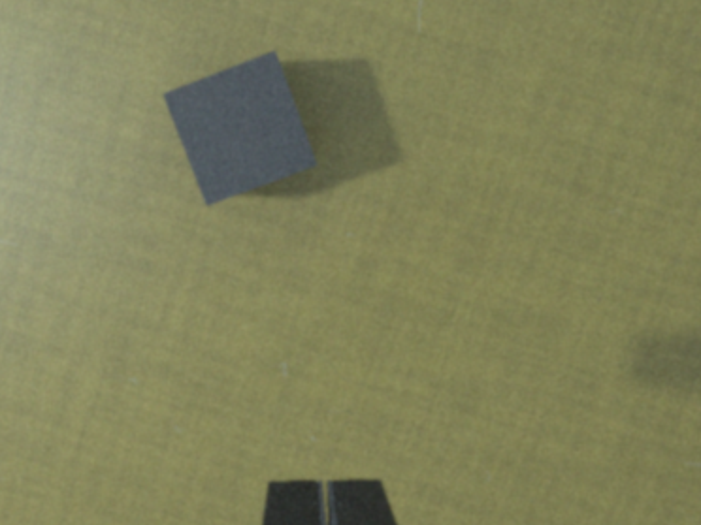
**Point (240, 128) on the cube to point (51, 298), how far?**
About 4.2 inches.

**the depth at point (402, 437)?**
Looks like 11.1 inches.

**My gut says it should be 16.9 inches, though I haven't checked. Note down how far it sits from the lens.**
It's roughly 11.1 inches from the lens.

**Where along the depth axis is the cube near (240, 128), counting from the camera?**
The depth is 8.6 inches.

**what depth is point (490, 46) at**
It's roughly 10.1 inches from the lens.

